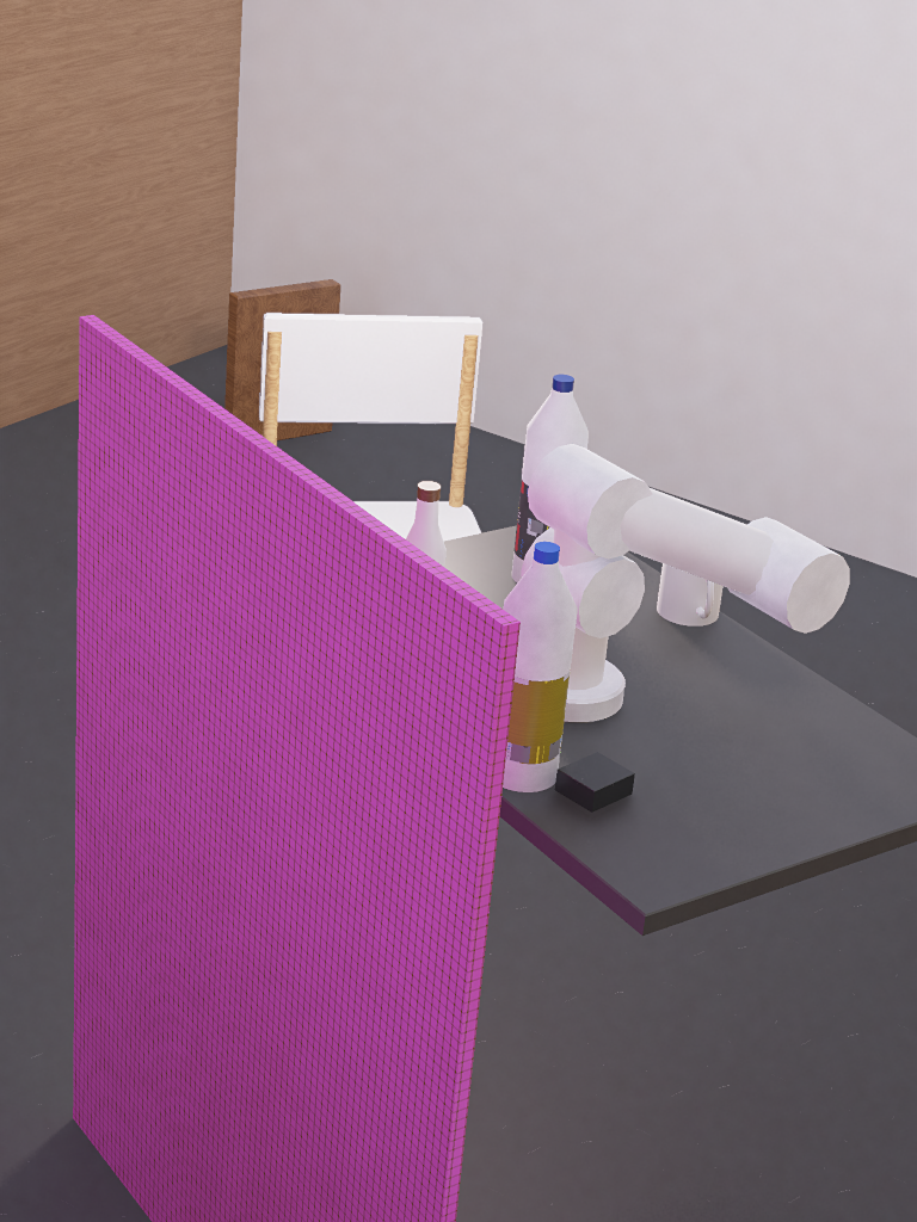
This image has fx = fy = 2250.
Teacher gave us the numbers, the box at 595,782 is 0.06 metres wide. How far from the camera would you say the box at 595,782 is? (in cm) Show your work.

Physical size = 6.0 cm (your figure)
Opposite edges: (567, 765), (621, 797)
Apparent size = √((621 - 567)² + (797 - 765)²) = 63 px
Distance = focal length · physical size / apparent size = 2250 · 6.0 / 63 = 214.3 cm
